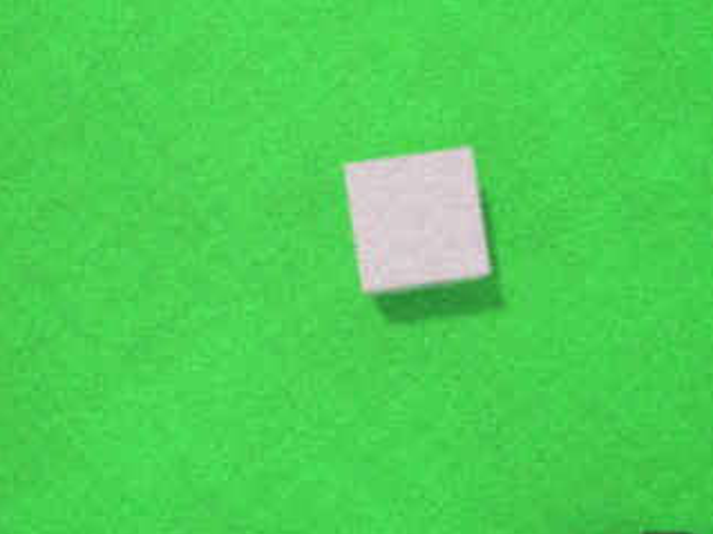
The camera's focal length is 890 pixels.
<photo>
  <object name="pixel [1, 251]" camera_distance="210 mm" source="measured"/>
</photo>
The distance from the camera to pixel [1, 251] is 210 mm.
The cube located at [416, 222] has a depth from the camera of 179 mm.
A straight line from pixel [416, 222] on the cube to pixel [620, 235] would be 54 mm long.
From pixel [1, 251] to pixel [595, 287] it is 134 mm.
